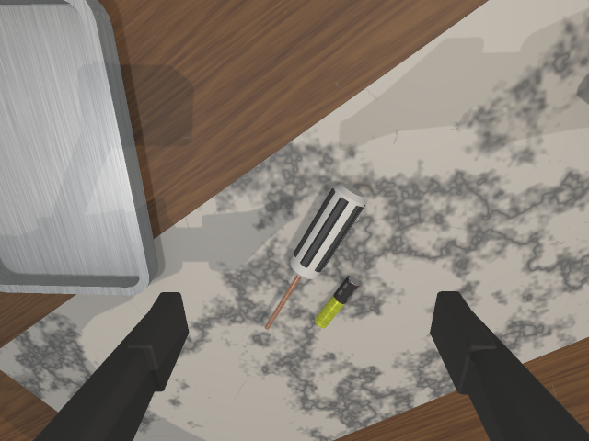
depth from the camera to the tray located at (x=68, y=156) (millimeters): 207
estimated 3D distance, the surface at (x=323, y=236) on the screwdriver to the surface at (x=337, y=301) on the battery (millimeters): 59
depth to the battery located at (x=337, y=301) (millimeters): 234
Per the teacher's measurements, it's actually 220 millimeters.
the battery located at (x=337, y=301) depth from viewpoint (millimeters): 220
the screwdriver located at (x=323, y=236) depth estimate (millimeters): 188
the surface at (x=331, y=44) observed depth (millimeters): 169
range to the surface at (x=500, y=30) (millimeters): 163
